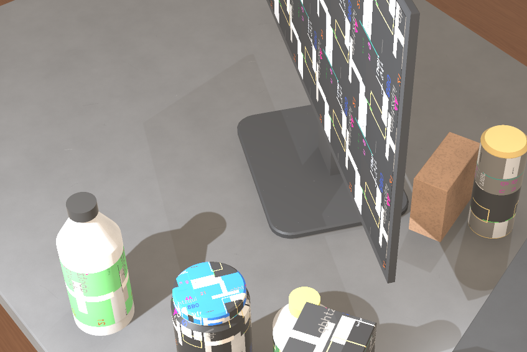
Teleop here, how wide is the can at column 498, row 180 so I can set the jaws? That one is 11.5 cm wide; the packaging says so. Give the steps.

Actual span ≈ 11.5 cm, as given
No estimate is needed, so the answer is 11.5 cm.
